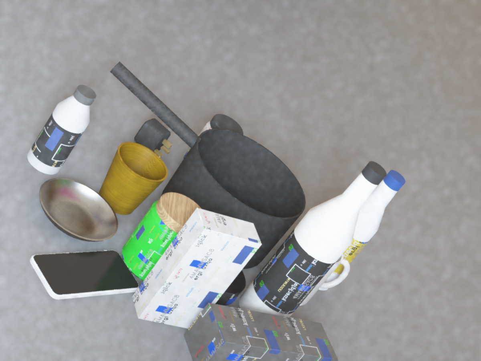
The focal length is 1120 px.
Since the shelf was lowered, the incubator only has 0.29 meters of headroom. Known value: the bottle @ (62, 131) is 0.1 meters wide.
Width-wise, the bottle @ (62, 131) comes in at 0.1 meters.
